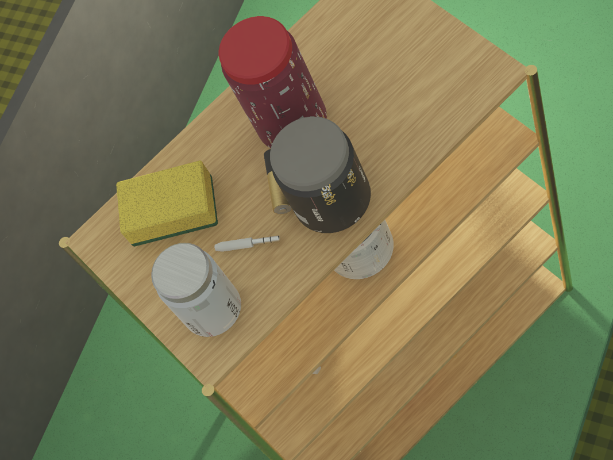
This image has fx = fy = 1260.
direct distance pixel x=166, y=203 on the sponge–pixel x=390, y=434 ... 2.1 ft
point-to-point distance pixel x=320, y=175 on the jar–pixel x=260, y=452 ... 2.5 ft
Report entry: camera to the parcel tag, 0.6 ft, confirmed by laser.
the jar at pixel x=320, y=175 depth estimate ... 4 ft
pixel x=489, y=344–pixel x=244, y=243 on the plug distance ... 2.1 ft
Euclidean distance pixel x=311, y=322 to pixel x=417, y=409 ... 1.5 ft
